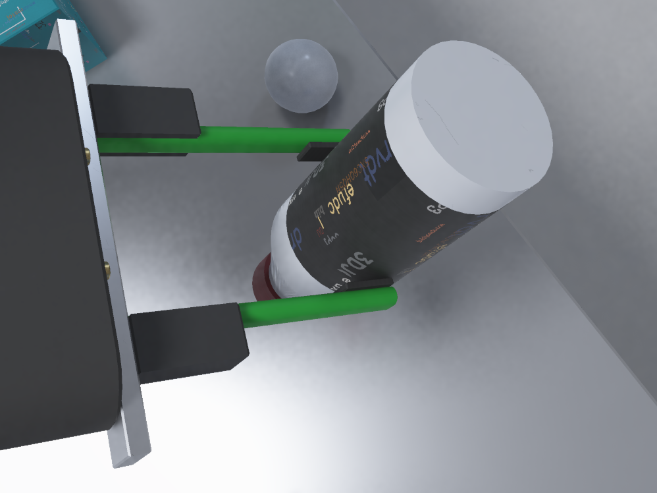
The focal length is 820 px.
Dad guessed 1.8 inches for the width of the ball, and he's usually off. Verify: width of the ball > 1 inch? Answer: yes
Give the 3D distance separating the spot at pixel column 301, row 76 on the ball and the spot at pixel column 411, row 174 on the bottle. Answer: ~9.9 inches
